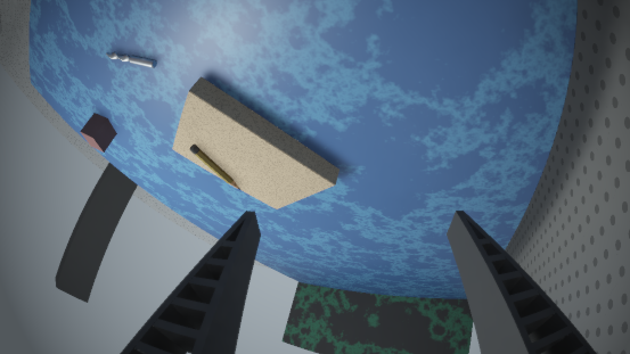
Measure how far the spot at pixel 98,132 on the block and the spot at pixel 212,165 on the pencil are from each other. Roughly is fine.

About 0.25 metres.

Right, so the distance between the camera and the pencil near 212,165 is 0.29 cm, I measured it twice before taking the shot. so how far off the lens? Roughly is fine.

It looks closer to 0.29 metres, so I'd double-check that 0.29 cm.

